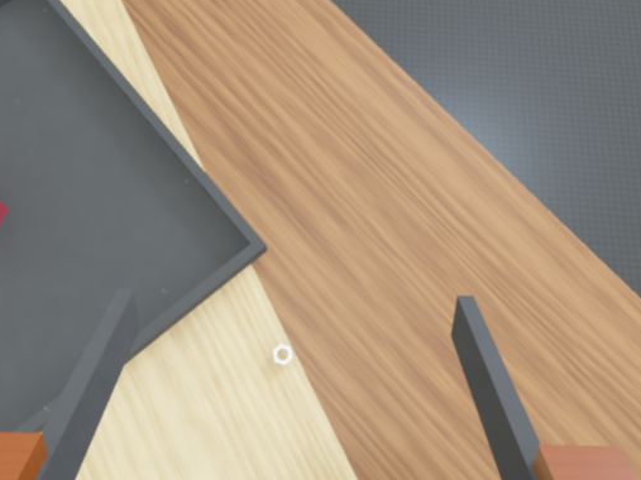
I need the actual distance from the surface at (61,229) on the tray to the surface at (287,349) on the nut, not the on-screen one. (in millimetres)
around 148 mm
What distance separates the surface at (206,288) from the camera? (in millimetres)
around 304 mm
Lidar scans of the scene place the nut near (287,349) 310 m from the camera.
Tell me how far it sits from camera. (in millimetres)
That 310 m doesn't fit this picture. I'd estimate 309 mm.
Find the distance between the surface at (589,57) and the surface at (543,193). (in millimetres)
around 376 mm
